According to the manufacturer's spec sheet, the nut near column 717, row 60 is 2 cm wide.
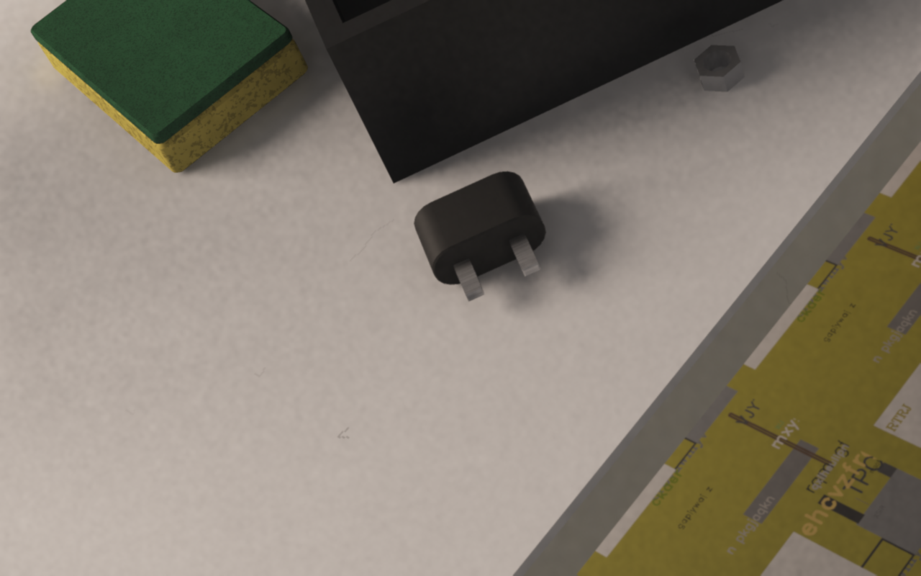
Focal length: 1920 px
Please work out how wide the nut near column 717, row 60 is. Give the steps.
Real span ≈ 2.0 cm (from the question)
No estimate is needed, so the answer is 2.0 cm.
